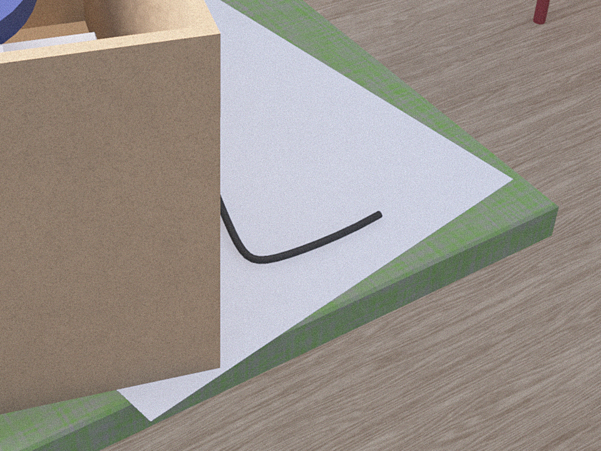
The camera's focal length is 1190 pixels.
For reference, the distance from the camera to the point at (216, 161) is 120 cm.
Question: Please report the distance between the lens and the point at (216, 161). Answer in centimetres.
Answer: 120

